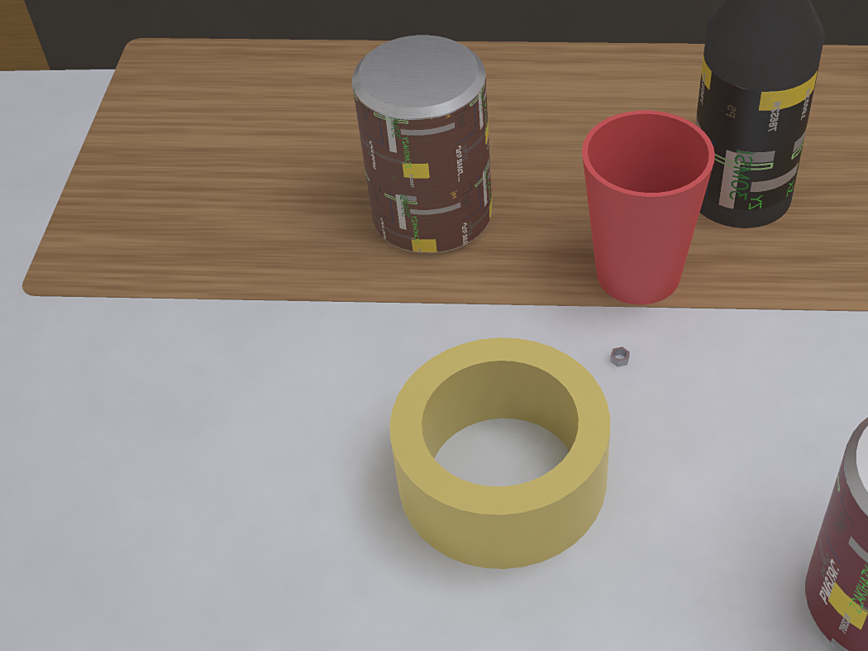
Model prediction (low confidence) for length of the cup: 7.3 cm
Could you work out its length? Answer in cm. about 10.6 cm
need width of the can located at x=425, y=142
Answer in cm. about 7.2 cm
